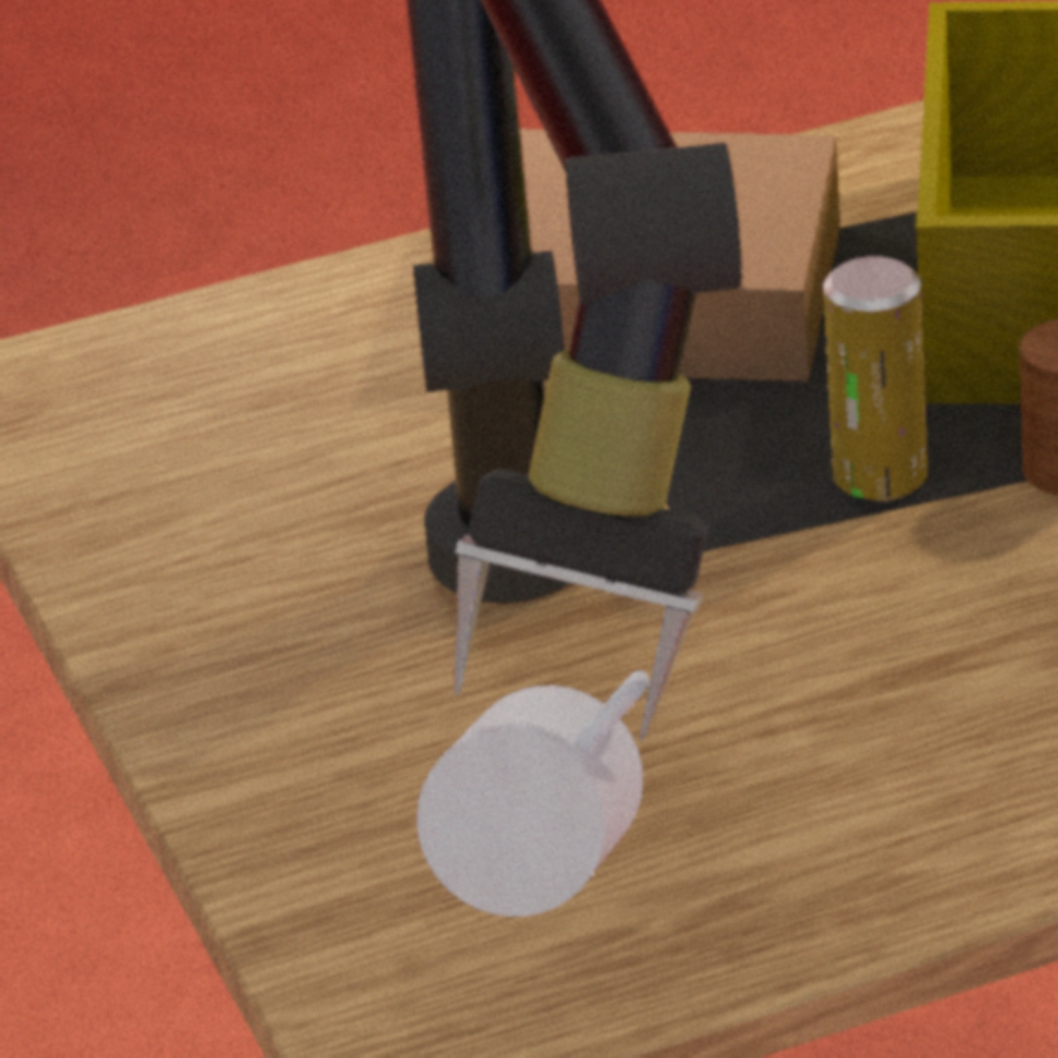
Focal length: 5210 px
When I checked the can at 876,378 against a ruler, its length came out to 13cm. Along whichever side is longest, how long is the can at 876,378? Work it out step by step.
Physical size = 13.0 cm (as stated)
So the length is 13.0 cm.
